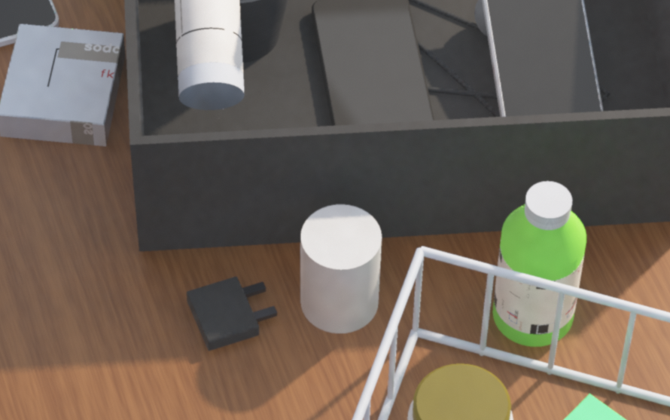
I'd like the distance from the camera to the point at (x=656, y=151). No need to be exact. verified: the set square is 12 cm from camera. Seen from the camera, the point at (x=656, y=151) lies at a depth of 166 cm.
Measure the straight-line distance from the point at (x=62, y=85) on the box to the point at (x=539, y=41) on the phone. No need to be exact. A string stretched from the point at (x=62, y=85) on the box to the point at (x=539, y=41) on the phone would measure 35 cm.
